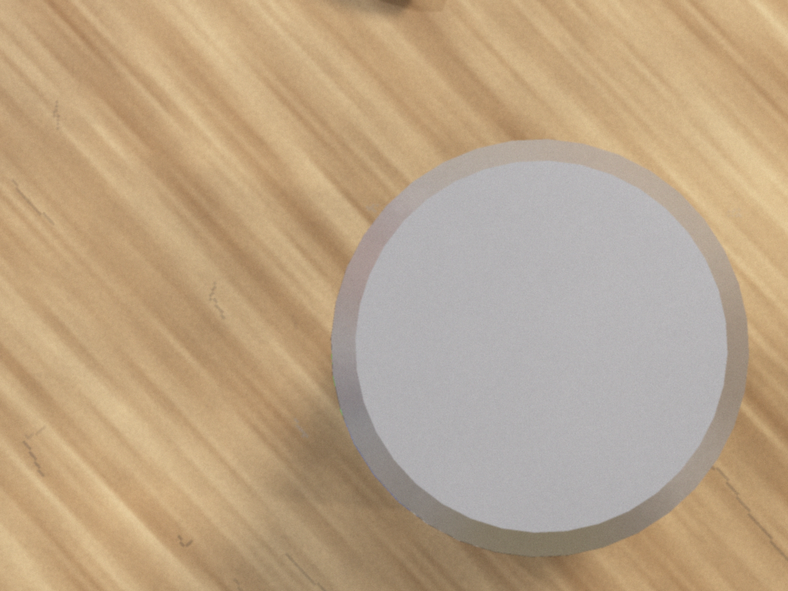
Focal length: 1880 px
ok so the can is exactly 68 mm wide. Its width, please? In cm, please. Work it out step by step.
Real size ~ 6.8 cm (your figure)
No estimate is needed, so the answer is 6.8 cm.
